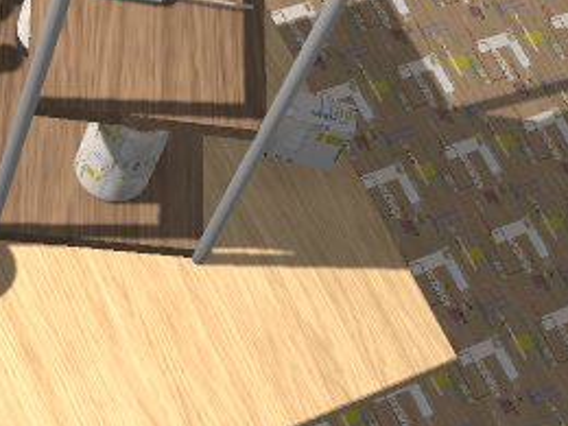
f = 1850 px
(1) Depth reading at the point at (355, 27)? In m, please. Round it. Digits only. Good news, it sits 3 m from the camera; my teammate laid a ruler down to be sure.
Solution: 3
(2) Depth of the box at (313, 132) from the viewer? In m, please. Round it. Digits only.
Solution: 1.7
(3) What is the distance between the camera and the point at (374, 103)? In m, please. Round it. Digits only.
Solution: 2.9
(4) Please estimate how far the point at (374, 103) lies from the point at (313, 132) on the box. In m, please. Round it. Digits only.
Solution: 1.2
